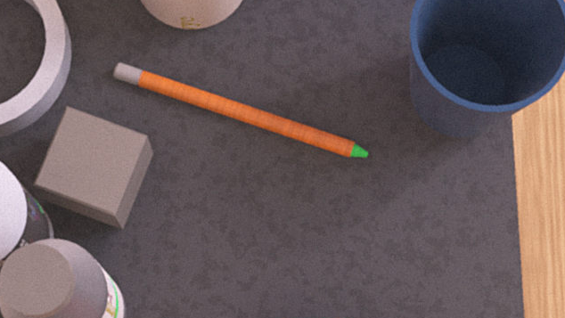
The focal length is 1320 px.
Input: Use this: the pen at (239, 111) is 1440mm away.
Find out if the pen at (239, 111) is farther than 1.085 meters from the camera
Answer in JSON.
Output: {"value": true}
